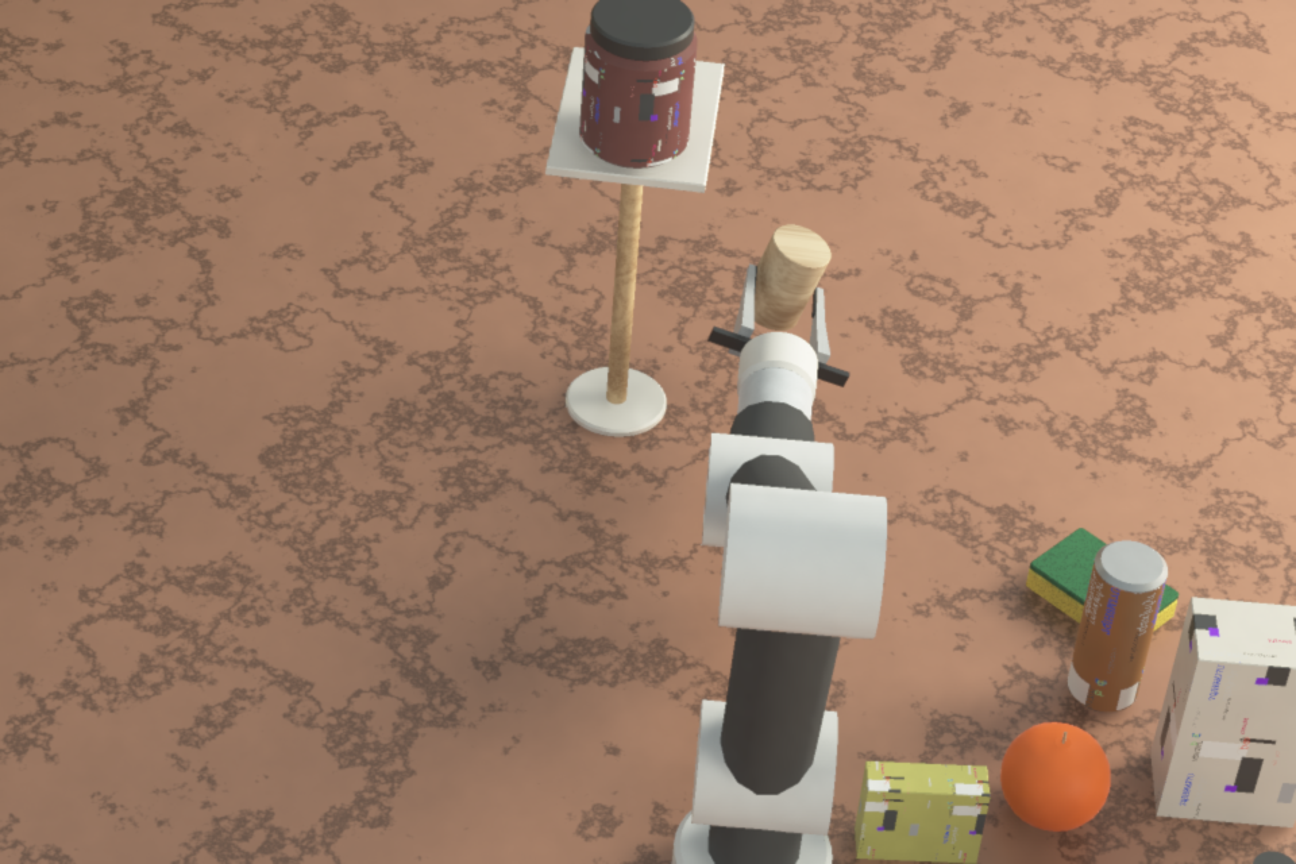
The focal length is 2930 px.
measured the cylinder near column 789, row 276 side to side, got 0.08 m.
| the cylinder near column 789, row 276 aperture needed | 0.08 m |
